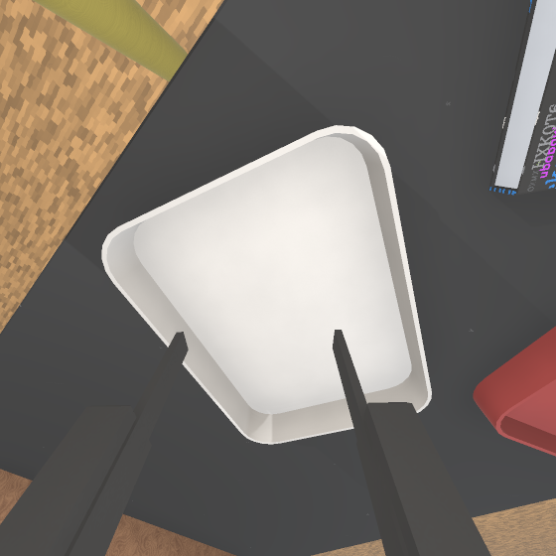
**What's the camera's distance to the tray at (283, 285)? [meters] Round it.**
0.17 m

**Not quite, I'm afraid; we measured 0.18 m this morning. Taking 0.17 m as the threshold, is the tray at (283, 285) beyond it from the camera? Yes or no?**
yes

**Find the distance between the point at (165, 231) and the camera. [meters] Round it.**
0.16 m

